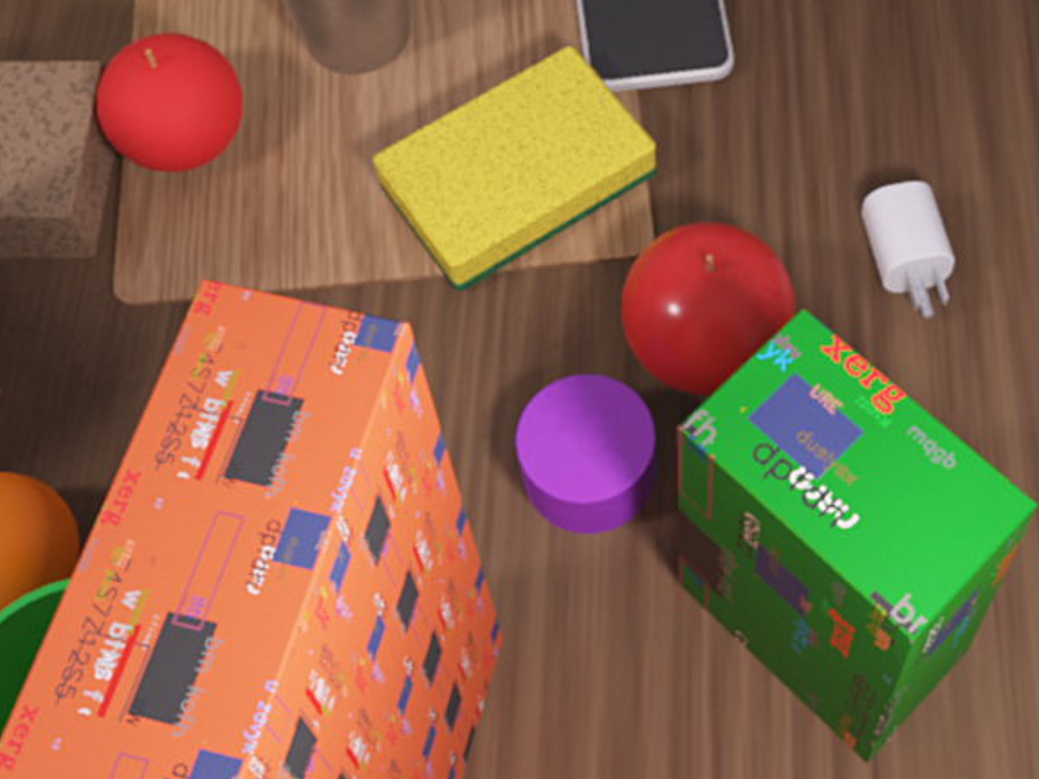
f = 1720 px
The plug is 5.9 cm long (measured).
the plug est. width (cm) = 3.1
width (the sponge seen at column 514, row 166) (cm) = 7.4
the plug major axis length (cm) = 5.9
